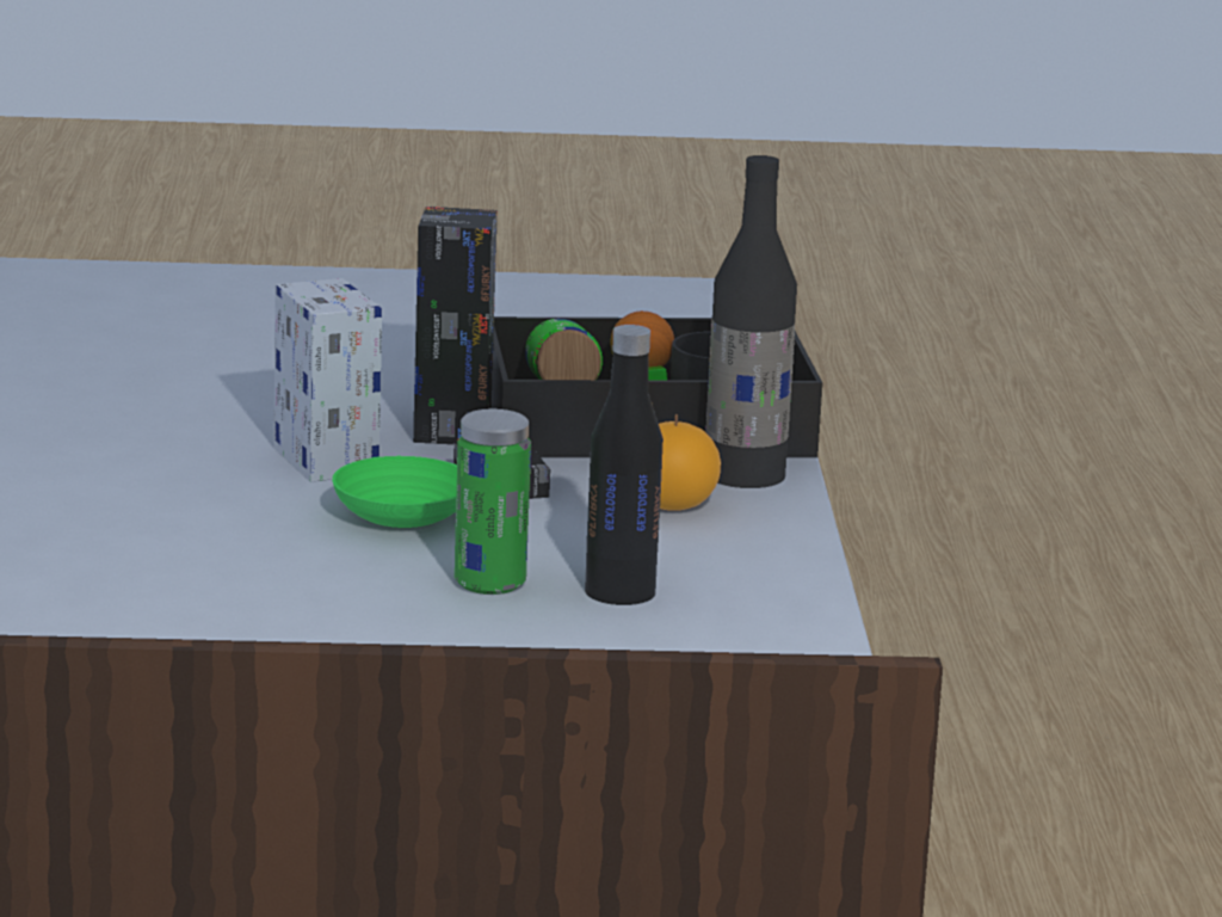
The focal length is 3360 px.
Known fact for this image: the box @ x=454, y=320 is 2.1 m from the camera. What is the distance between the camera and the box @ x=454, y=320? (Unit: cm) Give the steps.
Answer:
Depth = 210.0 cm (as stated)
There's nothing to calculate: the depth is 210.0 cm.
